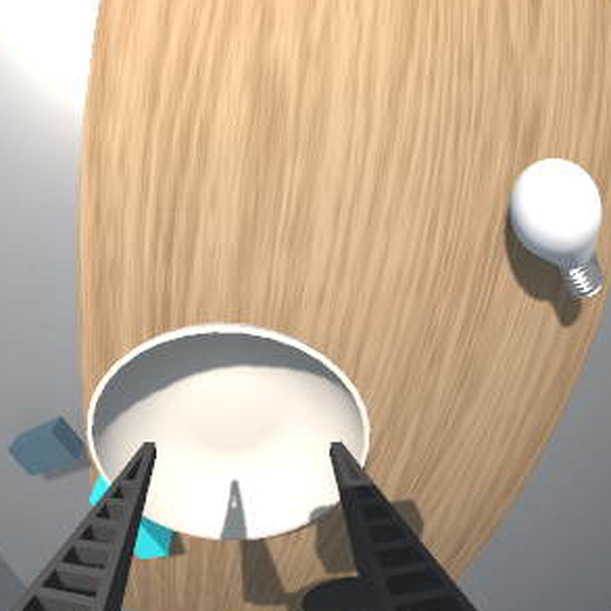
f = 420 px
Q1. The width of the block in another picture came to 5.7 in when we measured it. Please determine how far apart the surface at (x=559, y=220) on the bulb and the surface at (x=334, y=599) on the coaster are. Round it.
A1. That's roughly 15 in.

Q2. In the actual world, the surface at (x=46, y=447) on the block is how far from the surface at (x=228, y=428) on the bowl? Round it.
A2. Estimated: 5 in.

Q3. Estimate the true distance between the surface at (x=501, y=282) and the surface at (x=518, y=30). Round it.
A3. That's roughly 6 in.

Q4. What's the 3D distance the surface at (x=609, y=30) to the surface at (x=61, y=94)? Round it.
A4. My estimate is 14 in.

